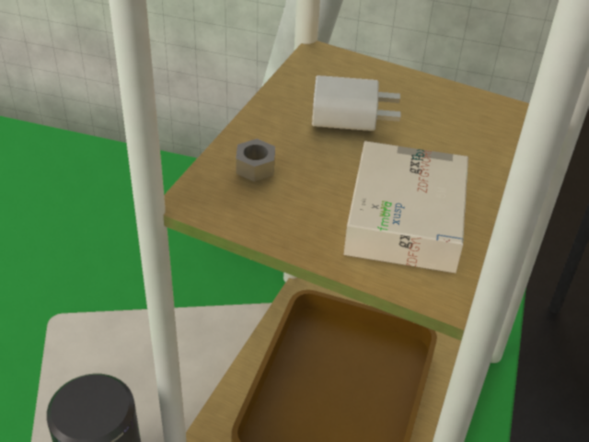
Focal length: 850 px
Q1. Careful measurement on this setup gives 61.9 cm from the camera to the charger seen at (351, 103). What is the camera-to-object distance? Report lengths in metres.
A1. 0.619 m

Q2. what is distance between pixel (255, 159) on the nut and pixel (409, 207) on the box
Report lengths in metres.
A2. roughly 0.128 m

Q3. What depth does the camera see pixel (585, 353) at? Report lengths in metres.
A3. roughly 2.031 m

